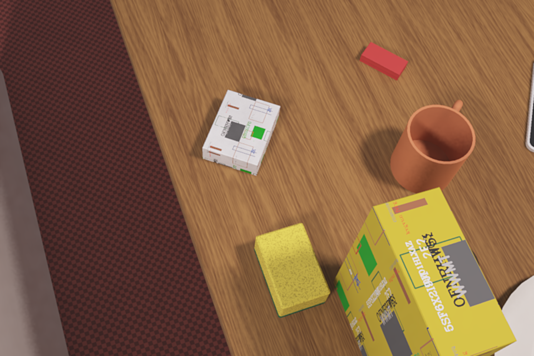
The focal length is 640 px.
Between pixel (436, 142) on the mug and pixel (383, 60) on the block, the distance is 134 mm.
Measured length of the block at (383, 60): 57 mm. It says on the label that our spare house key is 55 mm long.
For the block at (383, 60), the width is 29 mm.
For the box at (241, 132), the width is 70 mm.
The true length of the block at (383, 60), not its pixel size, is 57 mm.
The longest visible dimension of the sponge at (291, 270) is 90 mm.
